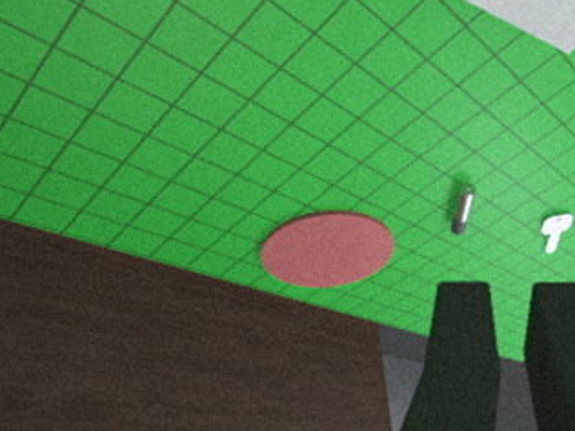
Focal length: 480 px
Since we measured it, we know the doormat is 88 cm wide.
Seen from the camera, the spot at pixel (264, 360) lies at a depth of 65 cm.
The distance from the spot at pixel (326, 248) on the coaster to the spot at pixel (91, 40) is 18 cm.
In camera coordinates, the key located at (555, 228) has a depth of 32 cm.
